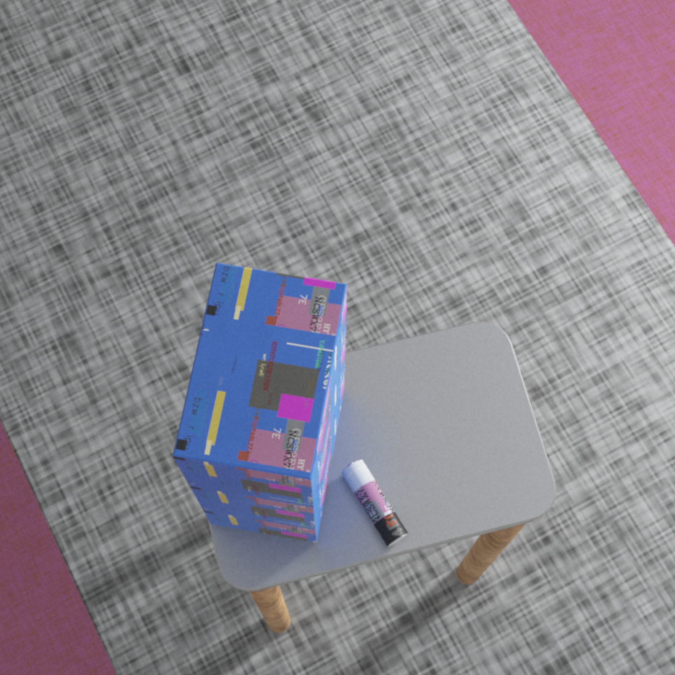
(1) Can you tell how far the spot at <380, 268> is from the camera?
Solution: 1065 mm
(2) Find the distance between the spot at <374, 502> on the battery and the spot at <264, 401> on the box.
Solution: 167 mm
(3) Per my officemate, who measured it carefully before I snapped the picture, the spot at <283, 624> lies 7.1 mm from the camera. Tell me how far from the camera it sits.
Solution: I think there's been a mix-up: it looks like 914 mm, not 7.1 mm.
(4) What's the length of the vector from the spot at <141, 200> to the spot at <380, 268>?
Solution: 229 mm
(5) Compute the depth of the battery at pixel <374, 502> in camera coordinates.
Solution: 667 mm
